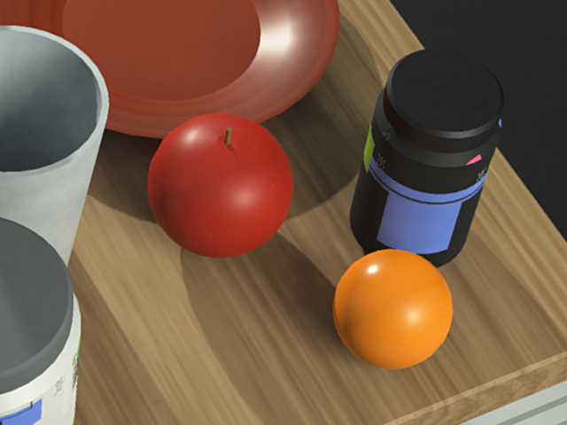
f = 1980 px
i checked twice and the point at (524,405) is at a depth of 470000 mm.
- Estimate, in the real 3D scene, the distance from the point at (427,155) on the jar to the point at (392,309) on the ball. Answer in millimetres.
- Approx. 73 mm.
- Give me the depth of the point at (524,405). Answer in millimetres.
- That 470000 mm doesn't fit this picture. I'd estimate 1757 mm.
